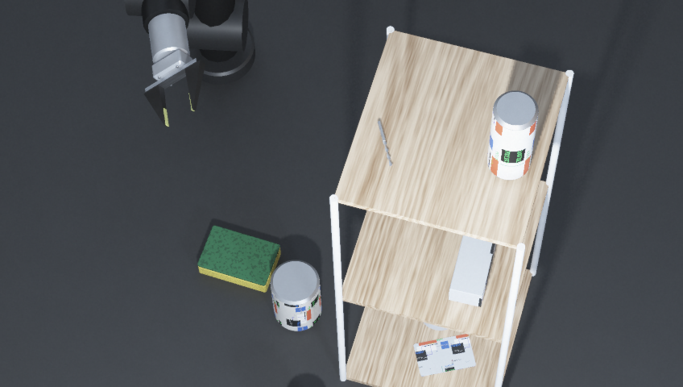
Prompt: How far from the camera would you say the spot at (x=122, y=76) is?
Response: 9.8 ft.

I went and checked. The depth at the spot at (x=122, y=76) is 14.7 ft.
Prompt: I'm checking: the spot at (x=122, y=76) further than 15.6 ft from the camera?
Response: No.

